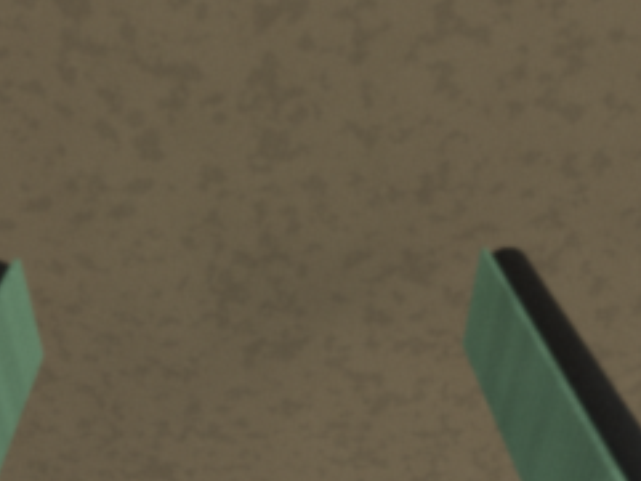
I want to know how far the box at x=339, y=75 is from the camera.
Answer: 9.7 centimetres
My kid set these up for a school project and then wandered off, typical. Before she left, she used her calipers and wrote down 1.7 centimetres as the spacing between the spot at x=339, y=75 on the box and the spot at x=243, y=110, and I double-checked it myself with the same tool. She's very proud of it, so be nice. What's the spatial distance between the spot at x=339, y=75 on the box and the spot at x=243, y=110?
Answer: 1.7 centimetres
